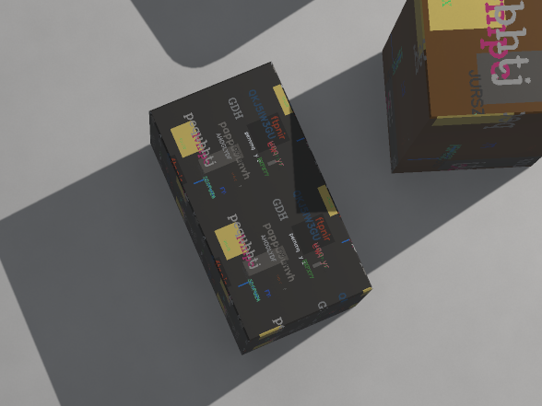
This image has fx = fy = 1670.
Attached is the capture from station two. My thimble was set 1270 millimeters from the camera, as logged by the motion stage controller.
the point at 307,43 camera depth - 902 millimeters
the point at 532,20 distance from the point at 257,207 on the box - 158 millimeters
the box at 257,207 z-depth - 806 millimeters
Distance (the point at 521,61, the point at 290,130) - 119 millimeters
